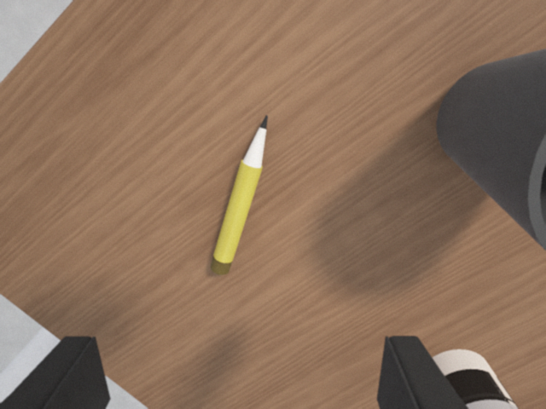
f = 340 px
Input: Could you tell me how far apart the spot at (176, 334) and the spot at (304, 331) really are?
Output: Approx. 3.2 inches.
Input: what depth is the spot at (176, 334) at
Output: Approx. 8.6 inches.
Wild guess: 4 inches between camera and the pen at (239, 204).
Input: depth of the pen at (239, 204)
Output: Approx. 6.7 inches.
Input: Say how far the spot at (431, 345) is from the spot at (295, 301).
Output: Approx. 3.7 inches.
